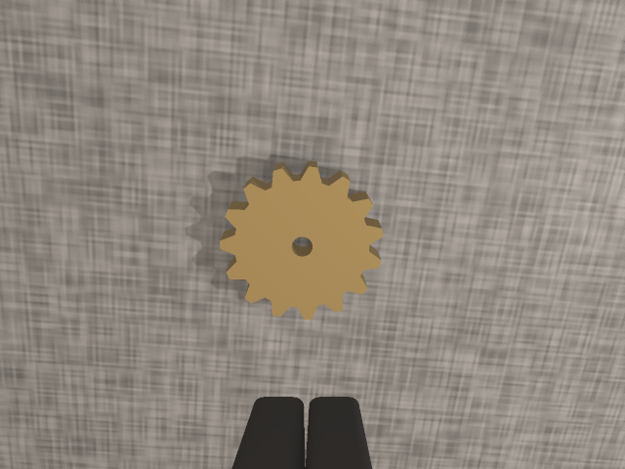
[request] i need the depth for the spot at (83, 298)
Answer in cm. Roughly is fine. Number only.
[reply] 18
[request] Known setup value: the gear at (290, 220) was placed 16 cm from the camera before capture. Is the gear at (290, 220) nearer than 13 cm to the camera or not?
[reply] No
